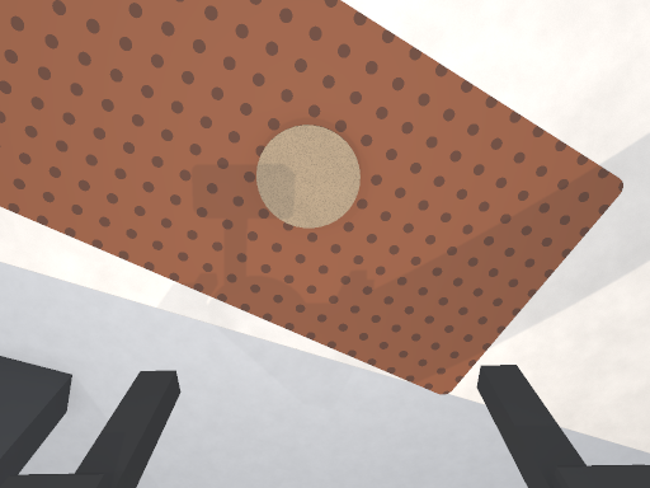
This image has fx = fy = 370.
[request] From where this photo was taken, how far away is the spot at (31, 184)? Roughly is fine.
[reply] 0.31 m
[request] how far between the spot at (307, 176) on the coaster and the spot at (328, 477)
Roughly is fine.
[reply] 1.65 m
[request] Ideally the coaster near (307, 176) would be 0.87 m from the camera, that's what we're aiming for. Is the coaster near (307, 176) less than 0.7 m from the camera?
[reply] Yes
